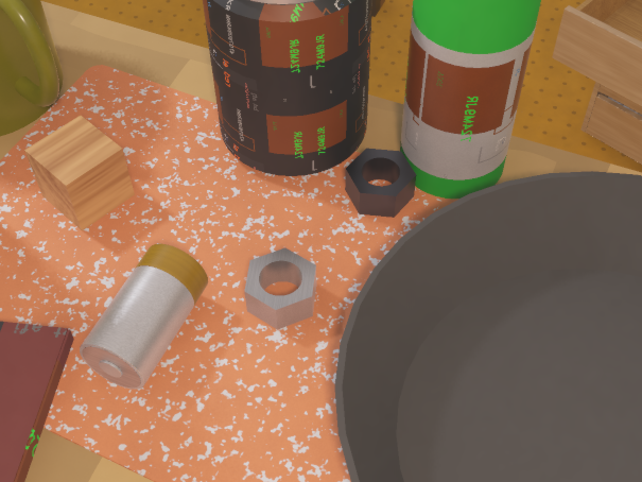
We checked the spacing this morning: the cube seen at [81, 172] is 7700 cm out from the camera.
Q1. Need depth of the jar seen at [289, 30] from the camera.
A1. ~40.5 cm

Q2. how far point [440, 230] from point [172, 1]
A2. ~185.2 cm

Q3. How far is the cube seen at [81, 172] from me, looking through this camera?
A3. Roughly 44.3 cm. The 7700 cm figure must have the wrong number or unit.

